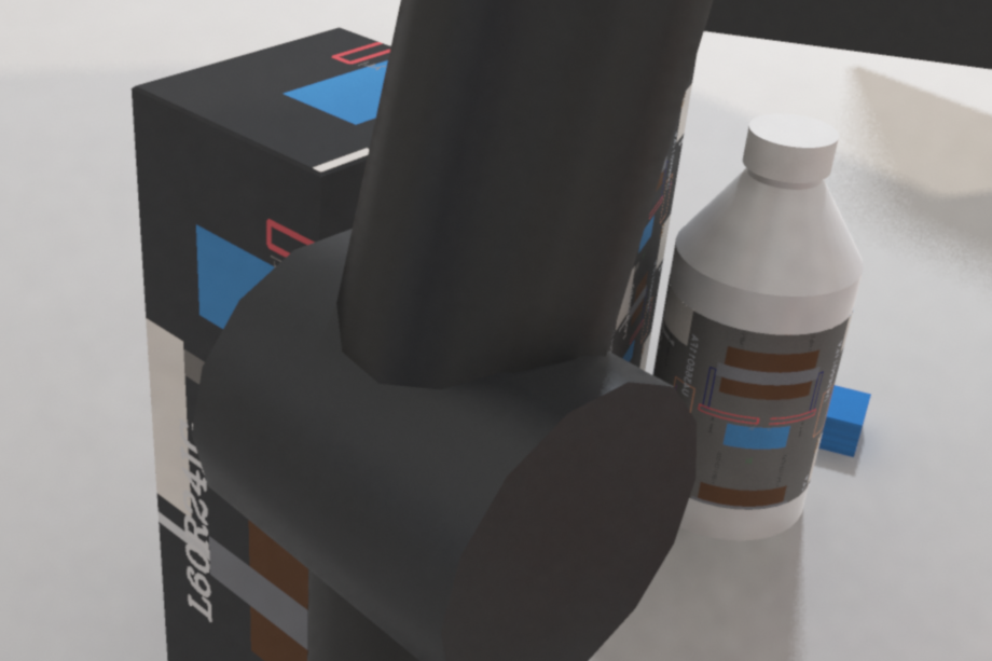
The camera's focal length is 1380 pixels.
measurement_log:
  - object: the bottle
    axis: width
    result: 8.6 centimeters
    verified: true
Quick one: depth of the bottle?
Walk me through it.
Actual size: about 8.6 cm (from the question)
Opposite edges: (665, 303), (842, 348)
Size in the image = sqrt((842 - 665)^2 + (348 - 303)^2) = 183 px
Depth = focal length * actual size / size in the image = 1380 * 8.6 / 183 = 64.9 cm
